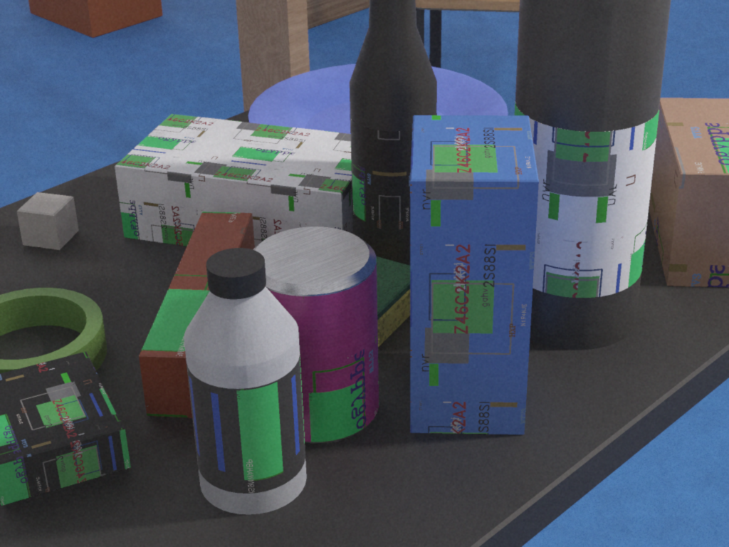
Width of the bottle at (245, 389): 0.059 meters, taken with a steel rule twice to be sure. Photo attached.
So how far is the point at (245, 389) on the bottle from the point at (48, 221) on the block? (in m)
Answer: roughly 0.35 meters
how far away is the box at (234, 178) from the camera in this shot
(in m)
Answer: roughly 0.903 meters
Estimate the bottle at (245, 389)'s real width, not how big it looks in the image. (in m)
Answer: 0.059 meters
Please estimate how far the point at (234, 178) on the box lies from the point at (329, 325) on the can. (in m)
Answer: roughly 0.245 meters
